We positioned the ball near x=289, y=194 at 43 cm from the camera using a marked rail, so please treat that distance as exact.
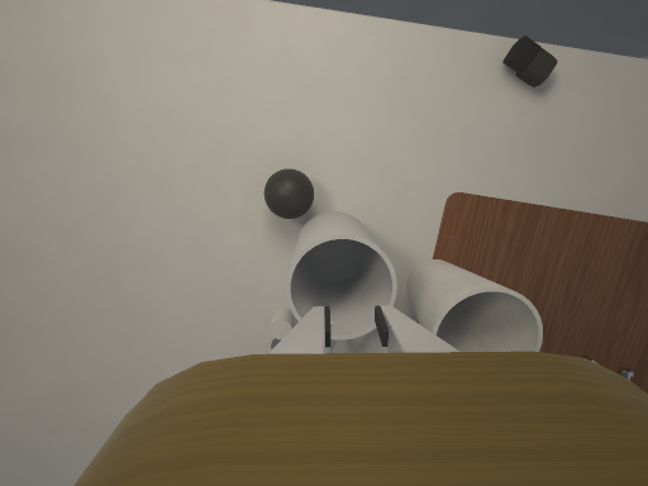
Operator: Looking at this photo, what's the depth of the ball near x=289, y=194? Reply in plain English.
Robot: Depth: 43 cm.
